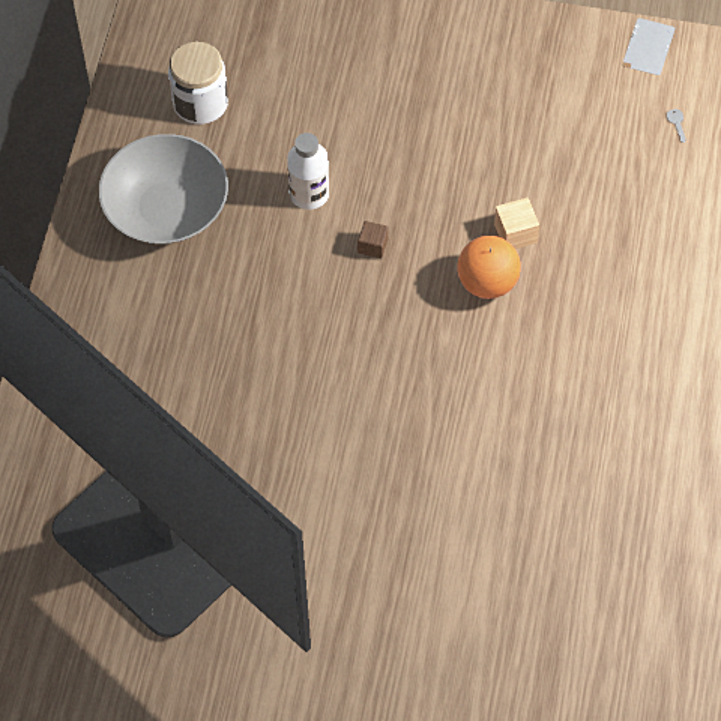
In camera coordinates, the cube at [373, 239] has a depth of 9.4 ft.
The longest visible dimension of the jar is 0.4 ft.
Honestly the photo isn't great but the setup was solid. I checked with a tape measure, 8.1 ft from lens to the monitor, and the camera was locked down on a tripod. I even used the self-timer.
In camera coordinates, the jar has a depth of 9.6 ft.
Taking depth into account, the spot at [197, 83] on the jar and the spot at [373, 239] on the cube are 1 ft apart.
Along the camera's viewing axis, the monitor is 8.1 ft out.
